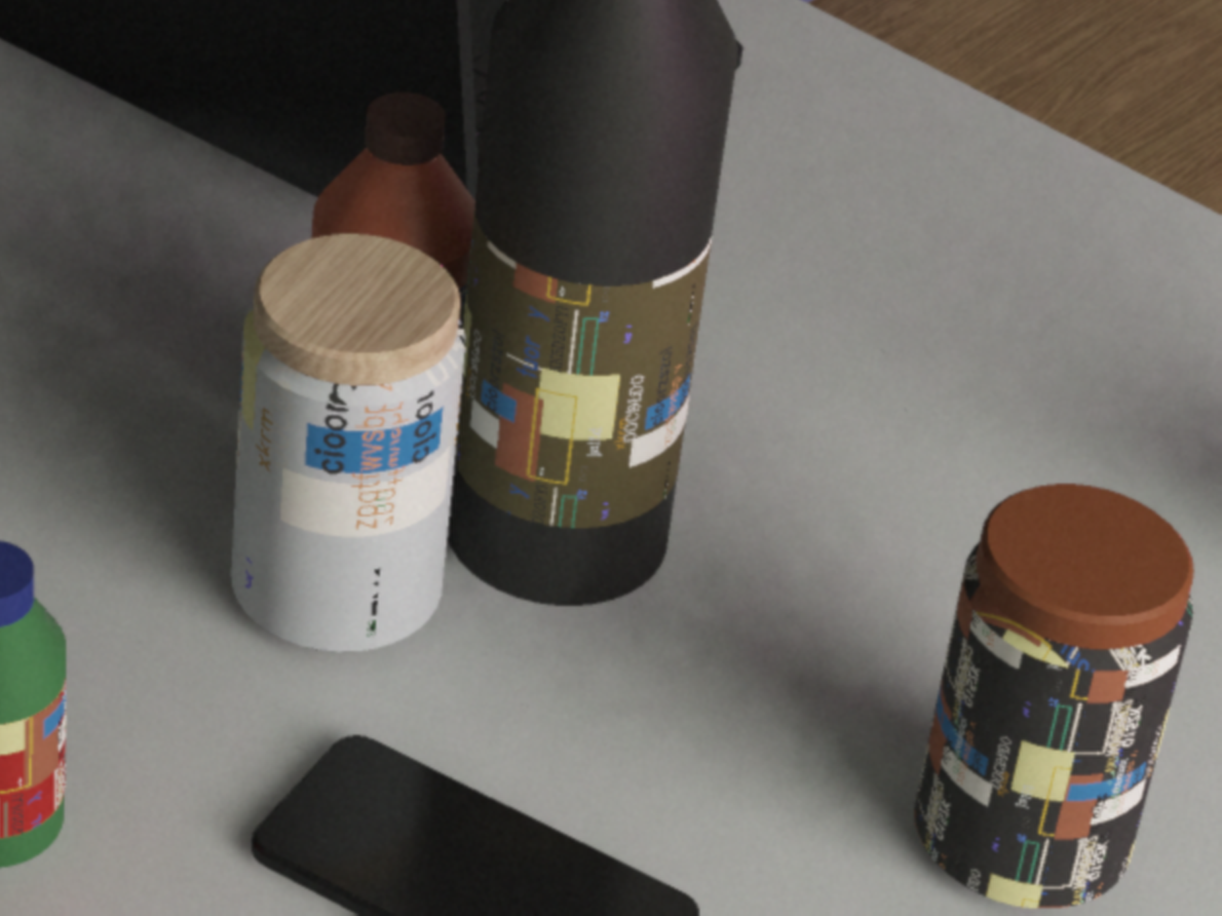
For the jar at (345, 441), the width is 0.08 m.
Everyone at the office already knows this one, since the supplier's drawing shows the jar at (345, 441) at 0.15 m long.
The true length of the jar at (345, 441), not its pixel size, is 0.15 m.
